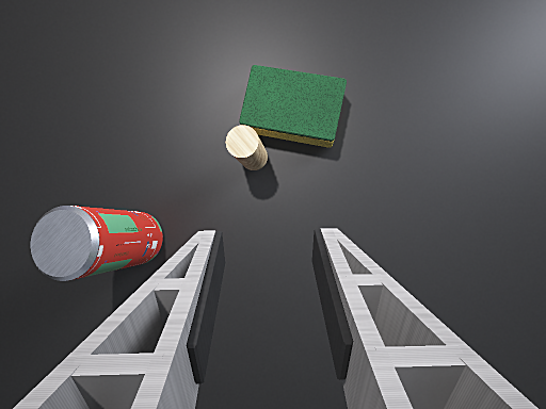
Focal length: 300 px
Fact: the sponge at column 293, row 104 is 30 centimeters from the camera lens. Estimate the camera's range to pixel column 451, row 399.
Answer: 4.3 centimeters
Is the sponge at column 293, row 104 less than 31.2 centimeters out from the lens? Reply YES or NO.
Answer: YES
